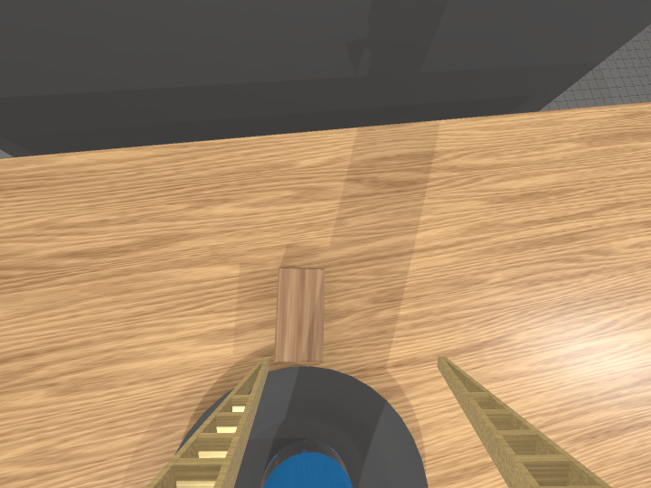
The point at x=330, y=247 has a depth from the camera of 347 millimetres.
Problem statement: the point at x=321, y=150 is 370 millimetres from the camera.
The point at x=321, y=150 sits 370 millimetres from the camera.
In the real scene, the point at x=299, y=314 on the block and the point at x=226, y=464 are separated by 230 millimetres, point to point.
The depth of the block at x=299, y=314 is 299 millimetres.
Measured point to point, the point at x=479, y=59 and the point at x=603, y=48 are 344 millimetres apart.
